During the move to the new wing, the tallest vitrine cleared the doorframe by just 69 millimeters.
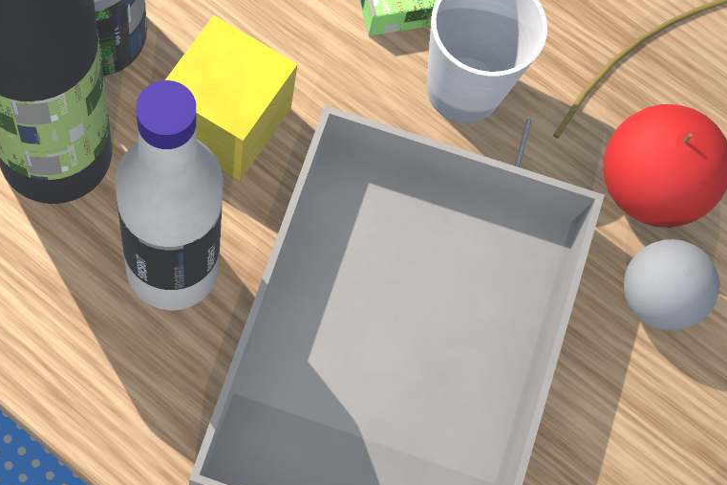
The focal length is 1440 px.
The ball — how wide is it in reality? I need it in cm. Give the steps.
Distance from the camera ≈ 88.0 cm
Opposite edges: (624, 285), (718, 285)
Apparent size = 718 − 624 = 94 px
Real size = distance from the camera × apparent size / focal length = 88.0 × 94 / 1440 = 5.7 cm
